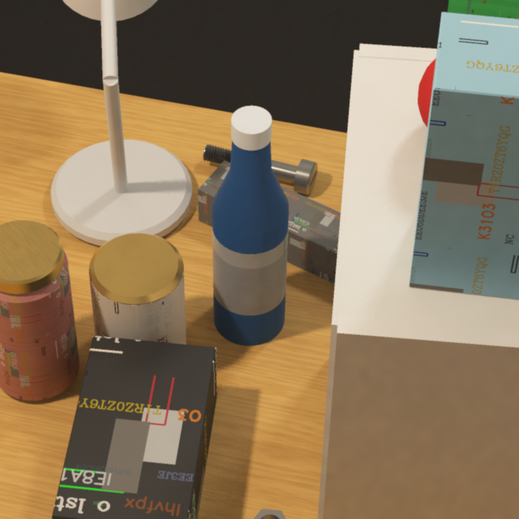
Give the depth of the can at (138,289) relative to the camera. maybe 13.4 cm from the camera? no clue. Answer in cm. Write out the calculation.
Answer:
Physical size: about 7.2 cm
Endpoints: (91, 291), (183, 287)
Size in the image = sqrt((183 - 91)^2 + (291 - 287)^2) = 92 px
Focal length: about 1640 px
Depth = focal length * physical size / size in the image = 1640 * 7.2 / 92 = 128.3 cm
